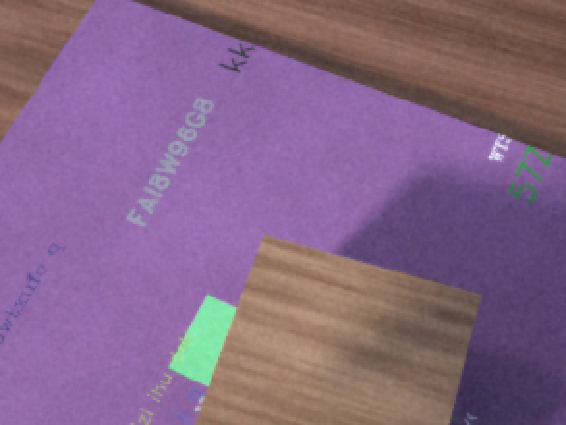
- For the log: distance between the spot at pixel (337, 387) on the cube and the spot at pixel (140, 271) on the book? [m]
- about 0.08m
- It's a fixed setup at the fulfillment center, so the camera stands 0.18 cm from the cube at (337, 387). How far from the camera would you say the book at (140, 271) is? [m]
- about 0.24m
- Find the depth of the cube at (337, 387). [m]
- It looks closer to 0.18m, so I'd double-check that 0.18 cm.
